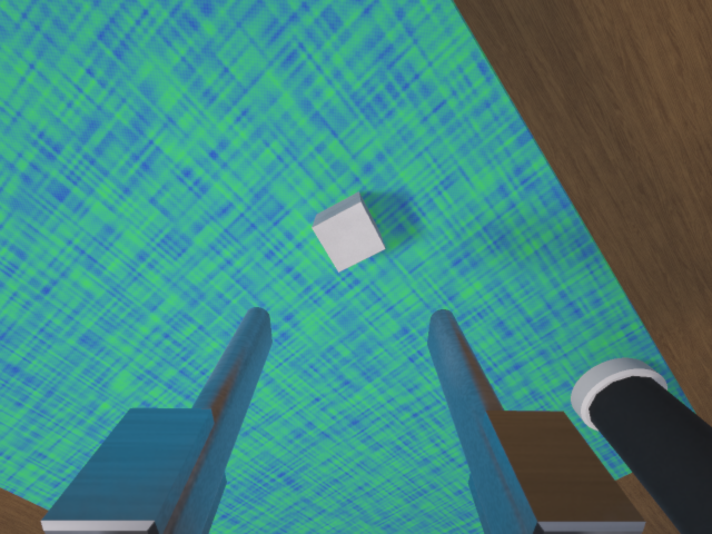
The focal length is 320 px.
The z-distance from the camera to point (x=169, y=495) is 6.3 centimeters.
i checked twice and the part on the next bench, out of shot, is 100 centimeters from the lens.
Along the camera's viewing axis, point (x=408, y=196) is 26.9 centimeters out.
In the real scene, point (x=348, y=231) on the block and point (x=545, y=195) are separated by 17.2 centimeters, point to point.
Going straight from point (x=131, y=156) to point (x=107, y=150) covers 1.8 centimeters.
